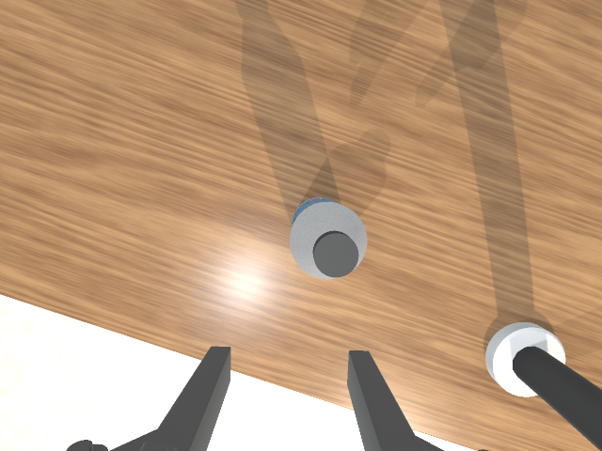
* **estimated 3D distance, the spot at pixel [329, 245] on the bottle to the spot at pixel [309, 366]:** 272 mm
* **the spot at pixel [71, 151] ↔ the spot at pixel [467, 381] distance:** 566 mm
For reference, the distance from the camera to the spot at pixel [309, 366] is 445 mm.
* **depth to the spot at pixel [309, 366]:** 445 mm
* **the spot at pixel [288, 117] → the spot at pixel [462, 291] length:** 302 mm
